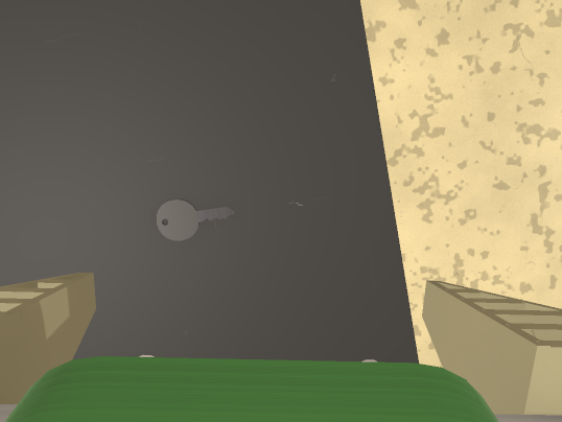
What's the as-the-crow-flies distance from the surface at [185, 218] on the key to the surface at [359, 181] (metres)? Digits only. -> 0.107
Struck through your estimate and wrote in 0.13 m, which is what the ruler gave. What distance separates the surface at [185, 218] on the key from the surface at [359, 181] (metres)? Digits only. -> 0.13
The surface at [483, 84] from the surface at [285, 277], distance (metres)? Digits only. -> 0.197
